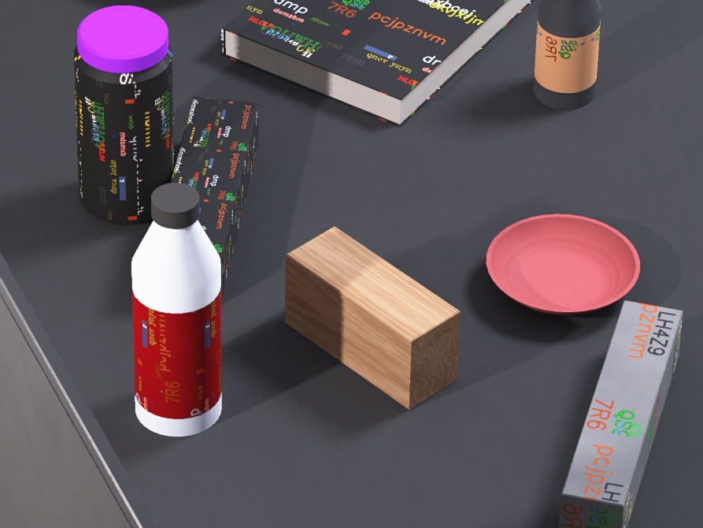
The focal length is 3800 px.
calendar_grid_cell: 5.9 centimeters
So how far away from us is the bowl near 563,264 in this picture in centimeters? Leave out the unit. 259
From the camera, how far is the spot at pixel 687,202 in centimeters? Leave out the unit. 265
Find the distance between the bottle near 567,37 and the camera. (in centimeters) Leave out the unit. 269
